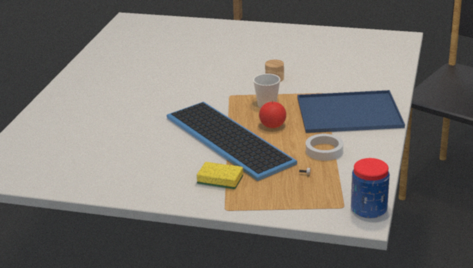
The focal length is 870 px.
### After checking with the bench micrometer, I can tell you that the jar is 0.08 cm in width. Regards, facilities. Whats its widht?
That 0.08 cm doesn't fit this picture. I'd estimate 0.08 m.

